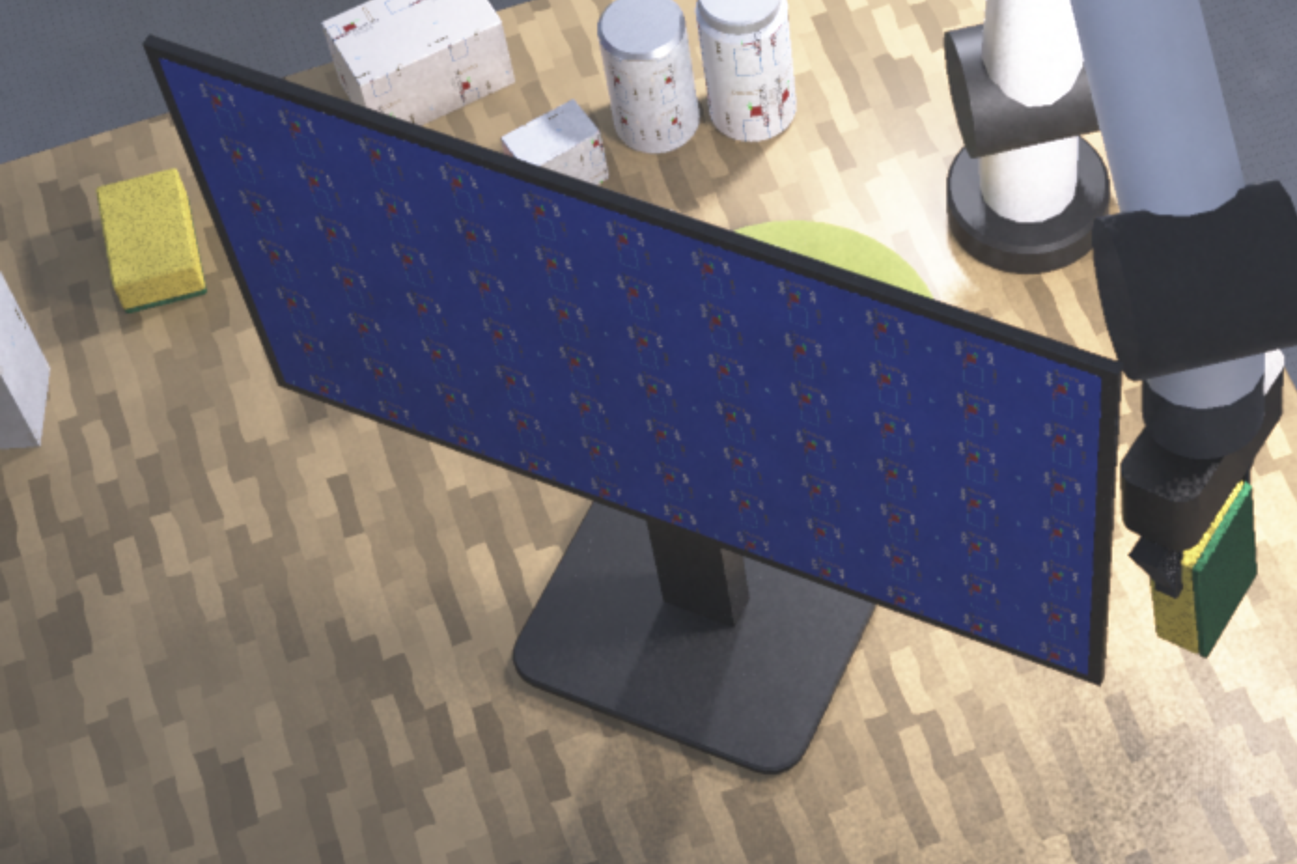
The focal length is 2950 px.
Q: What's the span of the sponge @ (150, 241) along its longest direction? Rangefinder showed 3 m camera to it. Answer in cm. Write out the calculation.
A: Distance ≈ 300.0 cm, as given
Edge pixels: (138, 177), (163, 305)
Size in the image = √((163 - 138)² + (305 - 177)²) = 130 px
Actual size = distance · size in the image / focal length = 300.0 · 130 / 2950 = 13.2 cm
